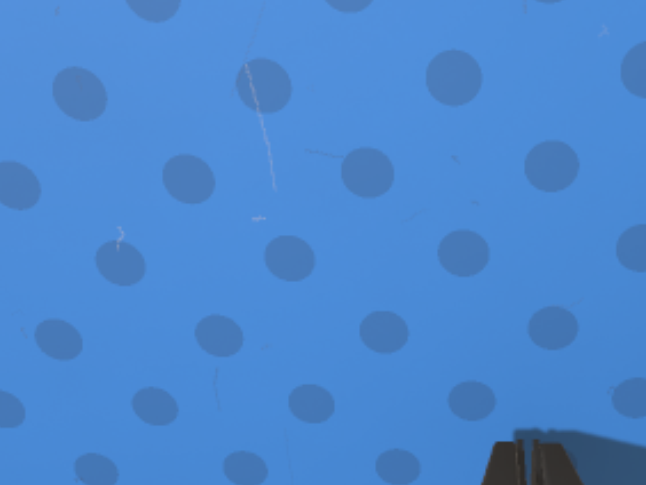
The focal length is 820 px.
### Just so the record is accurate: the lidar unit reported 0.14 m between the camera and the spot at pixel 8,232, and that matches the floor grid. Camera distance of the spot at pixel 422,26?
0.113 m.

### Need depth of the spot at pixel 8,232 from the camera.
0.14 m.

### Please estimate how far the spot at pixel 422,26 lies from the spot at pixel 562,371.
0.06 m.

